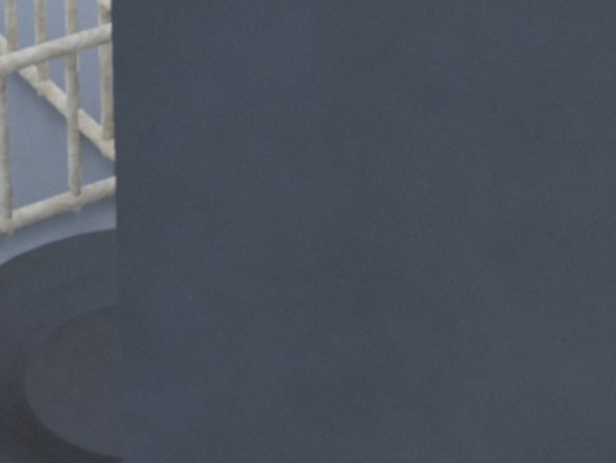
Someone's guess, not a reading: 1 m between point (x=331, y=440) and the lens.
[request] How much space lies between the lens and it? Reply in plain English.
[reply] It's 0.869 m away.
